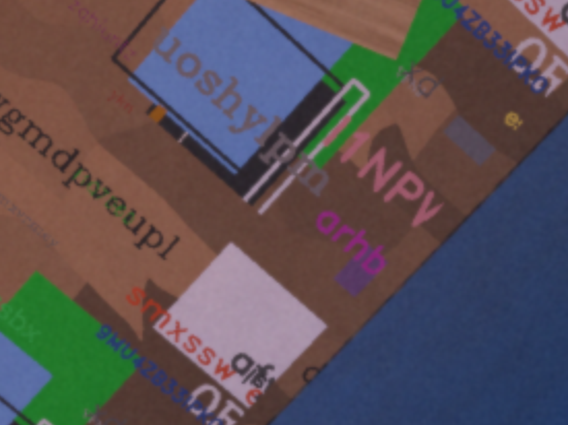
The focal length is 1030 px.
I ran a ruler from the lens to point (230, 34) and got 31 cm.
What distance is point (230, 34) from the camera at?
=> 31 cm.
